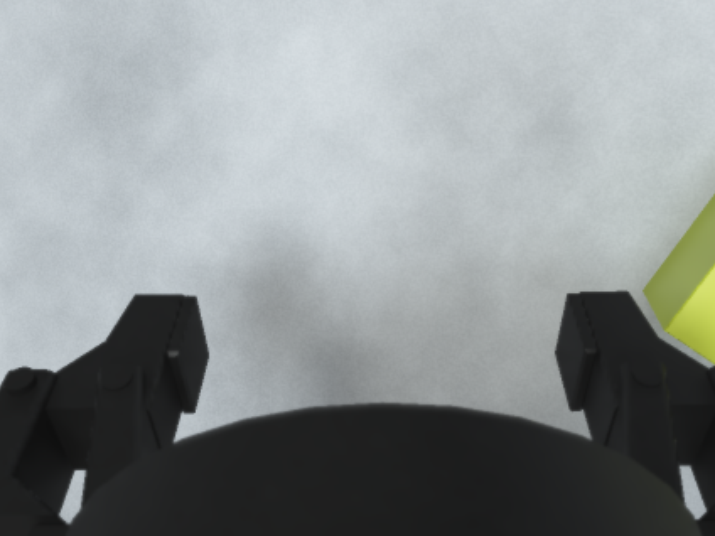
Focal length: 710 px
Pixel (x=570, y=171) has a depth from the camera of 192 millimeters.
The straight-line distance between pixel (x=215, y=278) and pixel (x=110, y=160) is 52 millimeters.
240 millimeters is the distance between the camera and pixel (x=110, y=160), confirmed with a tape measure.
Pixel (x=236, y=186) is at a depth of 228 millimeters.
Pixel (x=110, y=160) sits 240 millimeters from the camera.
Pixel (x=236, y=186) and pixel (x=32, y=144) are 78 millimeters apart.
